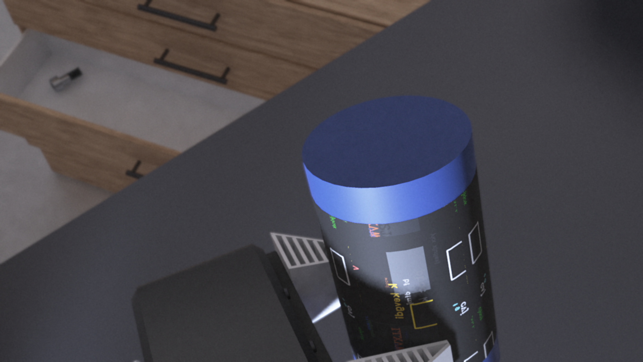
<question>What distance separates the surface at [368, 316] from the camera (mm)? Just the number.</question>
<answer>310</answer>
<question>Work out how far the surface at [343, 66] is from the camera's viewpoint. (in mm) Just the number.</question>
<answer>868</answer>
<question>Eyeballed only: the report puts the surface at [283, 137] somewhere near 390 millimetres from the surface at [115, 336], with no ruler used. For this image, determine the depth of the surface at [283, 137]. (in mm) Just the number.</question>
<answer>820</answer>
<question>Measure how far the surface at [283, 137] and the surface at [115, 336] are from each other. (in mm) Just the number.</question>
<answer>250</answer>
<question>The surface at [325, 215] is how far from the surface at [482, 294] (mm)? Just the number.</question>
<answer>70</answer>
